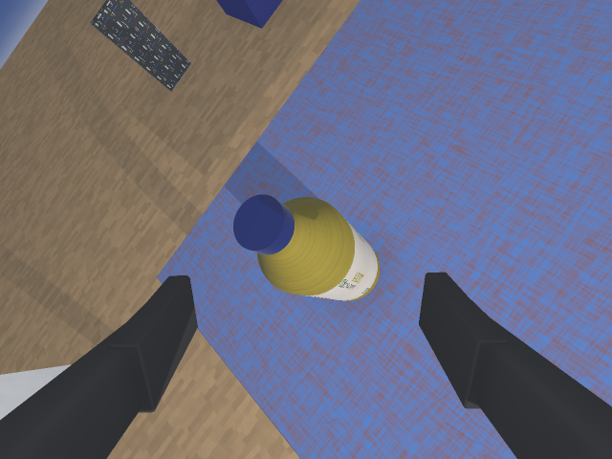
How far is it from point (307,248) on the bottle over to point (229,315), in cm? Roughly 22.5 cm.
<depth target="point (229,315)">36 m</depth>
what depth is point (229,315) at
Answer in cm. I think there's been a mix-up: it looks like 36 cm, not 36 m.
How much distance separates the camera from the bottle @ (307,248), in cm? Roughly 17.5 cm.
